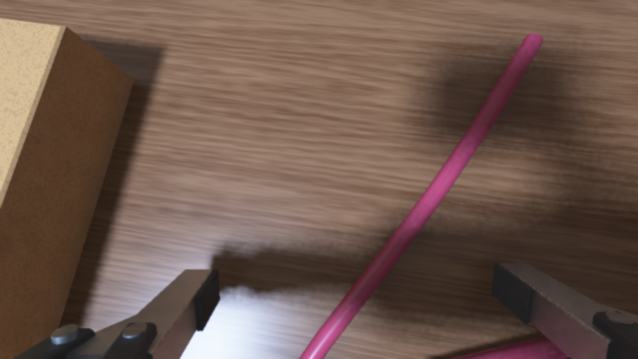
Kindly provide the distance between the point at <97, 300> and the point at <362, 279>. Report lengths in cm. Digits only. 9.9
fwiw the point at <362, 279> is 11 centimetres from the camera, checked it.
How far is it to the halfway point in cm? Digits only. 5.5
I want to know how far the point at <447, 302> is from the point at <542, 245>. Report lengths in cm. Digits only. 4.3
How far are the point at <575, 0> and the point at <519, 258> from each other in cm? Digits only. 11.7
